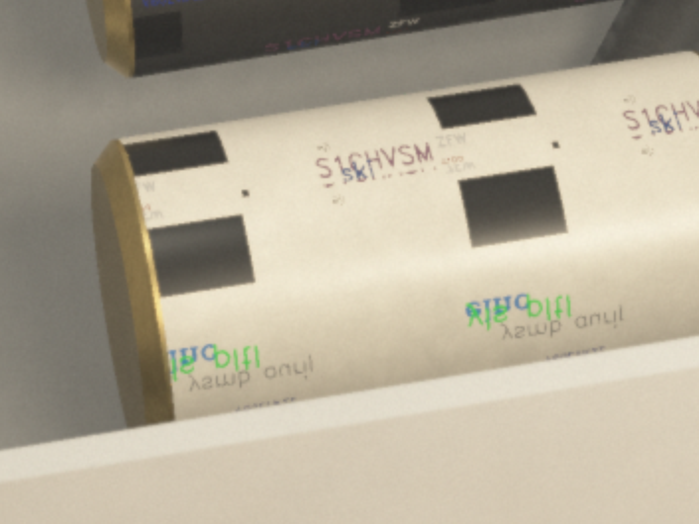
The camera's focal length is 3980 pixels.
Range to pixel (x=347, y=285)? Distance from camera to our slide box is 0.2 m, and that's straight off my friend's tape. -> about 0.73 m
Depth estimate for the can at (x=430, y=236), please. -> about 0.732 m
